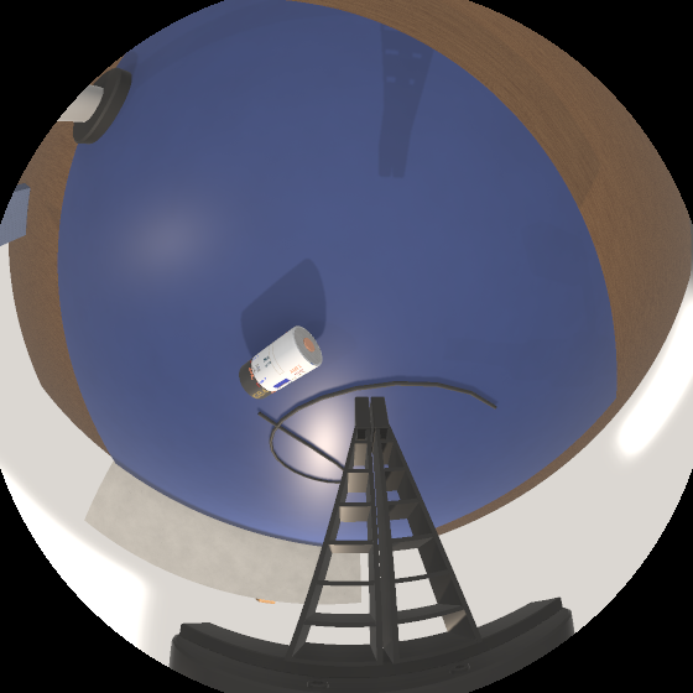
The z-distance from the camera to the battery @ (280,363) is 15 centimeters.
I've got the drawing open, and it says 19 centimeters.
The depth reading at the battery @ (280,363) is 19 centimeters.
